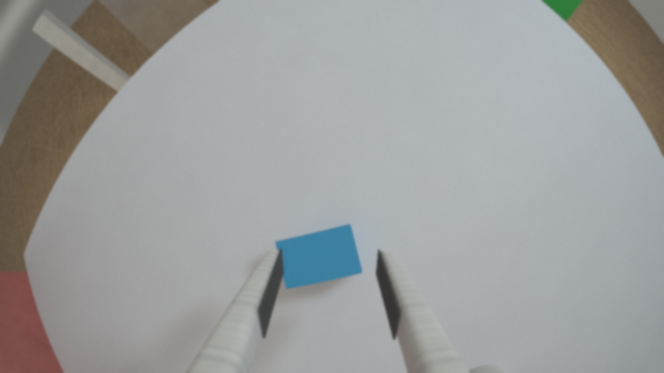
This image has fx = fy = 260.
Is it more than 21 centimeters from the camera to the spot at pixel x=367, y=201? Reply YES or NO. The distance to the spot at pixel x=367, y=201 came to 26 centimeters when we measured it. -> YES
